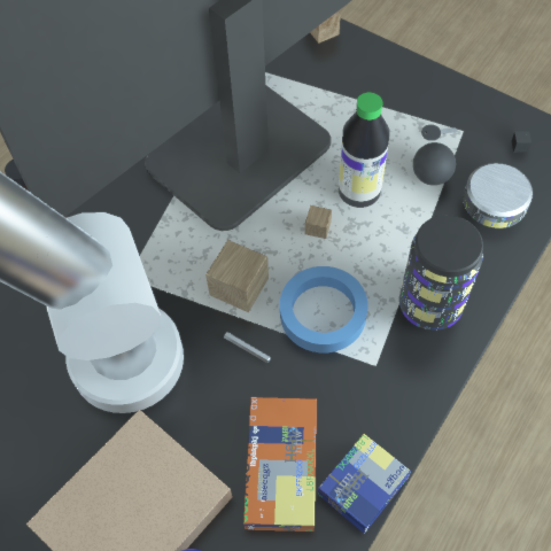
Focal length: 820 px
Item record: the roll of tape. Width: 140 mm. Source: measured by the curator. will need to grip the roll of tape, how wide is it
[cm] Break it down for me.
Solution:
Actual span: about 14.0 cm (your figure)
No estimate is needed, so the answer is 14.0 cm.
